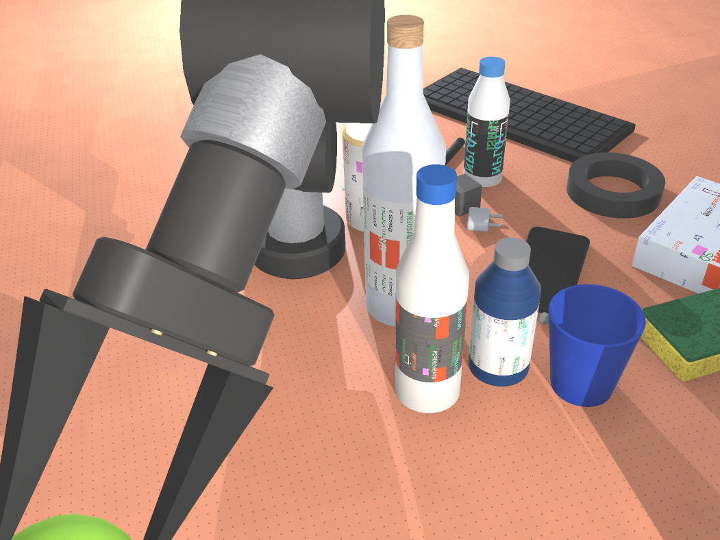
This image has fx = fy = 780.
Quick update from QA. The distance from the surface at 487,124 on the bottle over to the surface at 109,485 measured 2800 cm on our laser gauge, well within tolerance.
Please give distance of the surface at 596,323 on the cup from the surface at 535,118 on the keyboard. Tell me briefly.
46.4 cm or so.
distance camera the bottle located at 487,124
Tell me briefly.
93.1 cm.
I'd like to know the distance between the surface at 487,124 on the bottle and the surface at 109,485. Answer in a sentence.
I think there's been a mix-up: it looks like 58.1 cm, not 2800 cm.
